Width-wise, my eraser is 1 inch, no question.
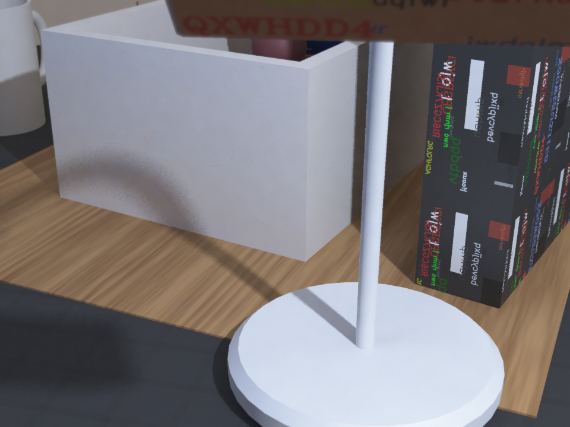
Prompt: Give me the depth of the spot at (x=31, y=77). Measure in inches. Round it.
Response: approximately 28 inches

